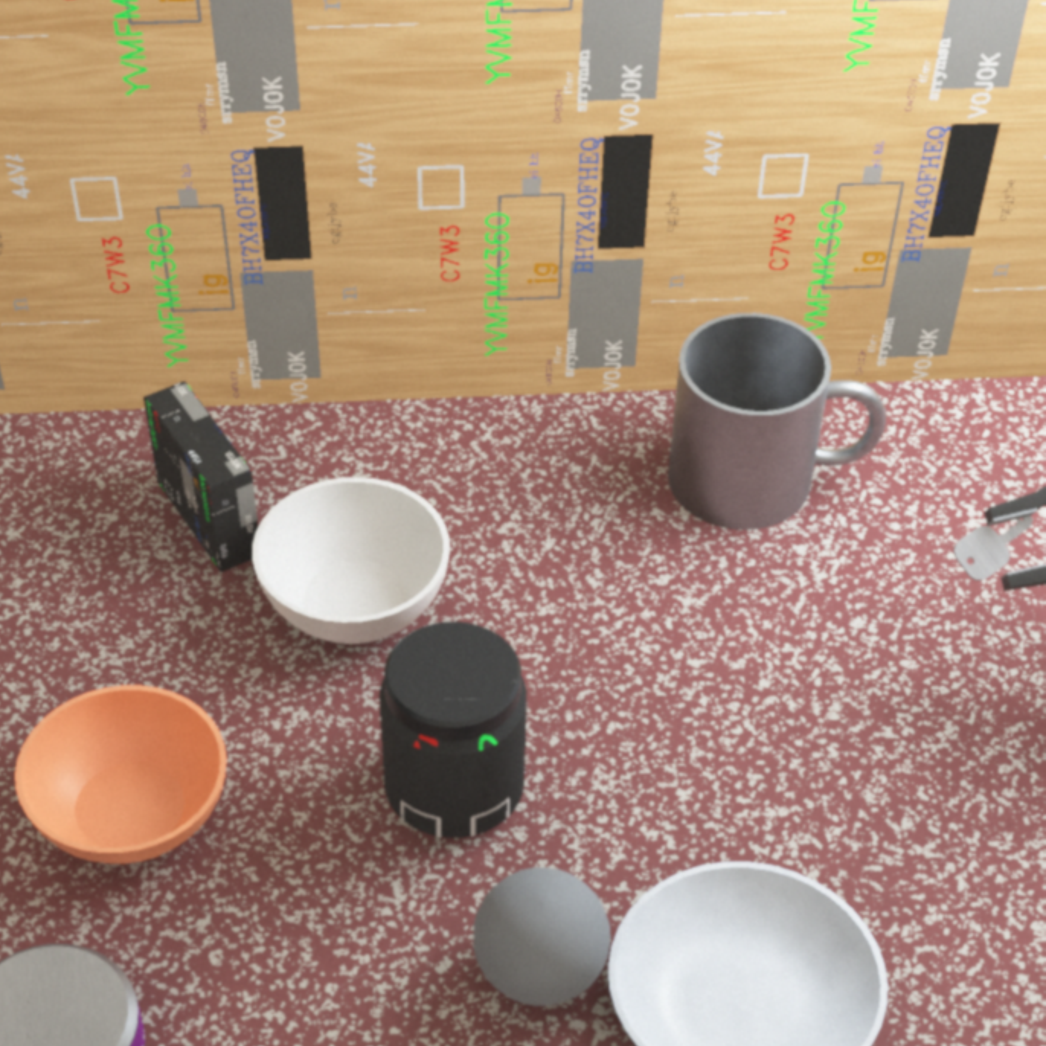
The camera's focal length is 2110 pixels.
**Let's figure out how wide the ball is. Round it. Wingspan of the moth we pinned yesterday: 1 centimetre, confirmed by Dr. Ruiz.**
6 centimetres

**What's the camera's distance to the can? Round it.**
99 centimetres

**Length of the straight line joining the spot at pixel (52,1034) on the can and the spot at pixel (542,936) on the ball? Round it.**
23 centimetres

